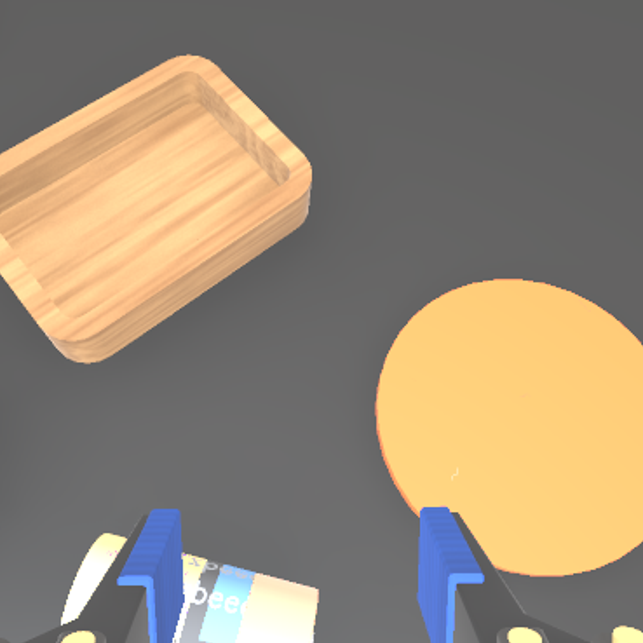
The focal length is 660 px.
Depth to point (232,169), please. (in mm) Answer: 250 millimetres
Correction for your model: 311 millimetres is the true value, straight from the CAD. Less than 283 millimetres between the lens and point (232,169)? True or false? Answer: false
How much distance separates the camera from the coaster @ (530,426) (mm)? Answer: 269 millimetres
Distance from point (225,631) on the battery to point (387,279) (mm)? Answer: 163 millimetres
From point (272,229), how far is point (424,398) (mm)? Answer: 97 millimetres
